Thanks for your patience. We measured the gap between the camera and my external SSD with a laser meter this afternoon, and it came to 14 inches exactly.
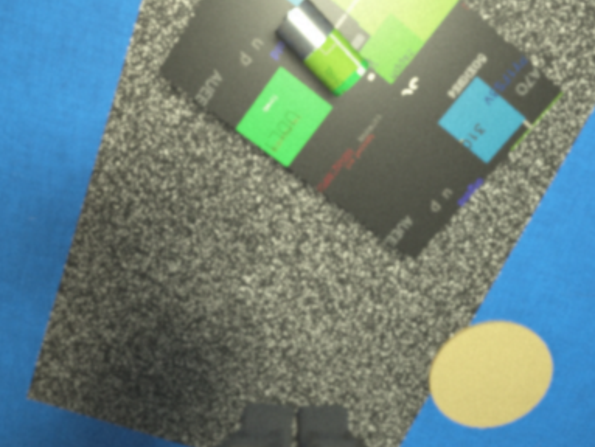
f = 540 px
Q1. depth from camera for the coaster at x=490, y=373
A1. 16.4 inches.

